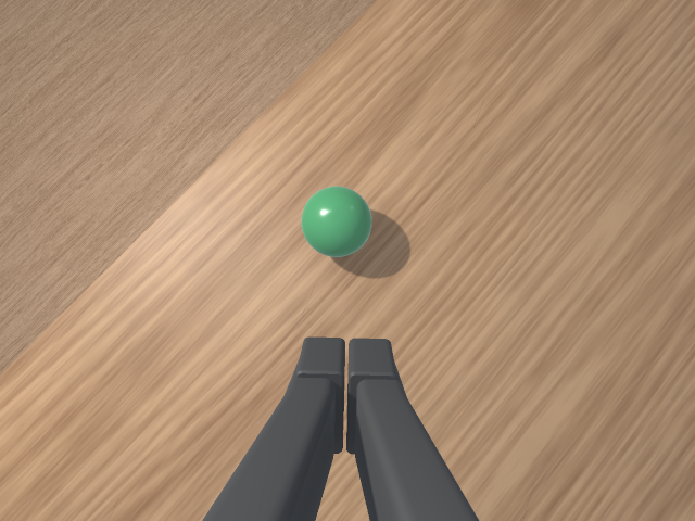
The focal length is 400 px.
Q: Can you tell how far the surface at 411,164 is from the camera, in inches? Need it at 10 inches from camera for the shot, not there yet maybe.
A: 17
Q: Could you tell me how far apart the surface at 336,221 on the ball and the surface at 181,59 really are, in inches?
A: 45
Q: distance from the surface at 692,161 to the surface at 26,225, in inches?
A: 57
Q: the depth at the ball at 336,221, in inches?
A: 14
